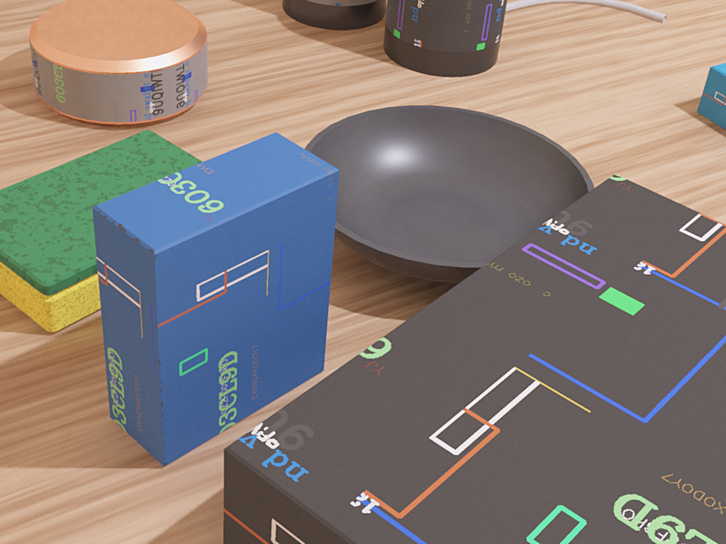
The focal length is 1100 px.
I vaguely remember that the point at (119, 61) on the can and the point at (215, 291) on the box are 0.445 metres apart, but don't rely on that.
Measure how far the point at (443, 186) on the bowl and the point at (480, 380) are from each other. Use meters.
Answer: 0.192
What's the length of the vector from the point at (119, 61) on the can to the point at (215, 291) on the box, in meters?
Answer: 0.212
